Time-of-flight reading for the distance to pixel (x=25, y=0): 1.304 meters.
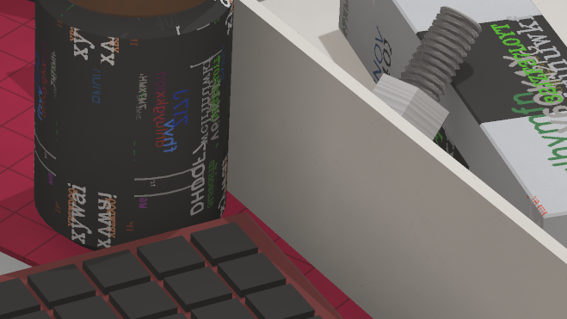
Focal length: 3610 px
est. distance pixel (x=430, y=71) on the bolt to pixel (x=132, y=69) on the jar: 0.108 meters
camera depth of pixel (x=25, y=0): 1.304 meters
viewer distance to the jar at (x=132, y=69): 1.124 meters
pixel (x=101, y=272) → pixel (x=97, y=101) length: 0.053 meters
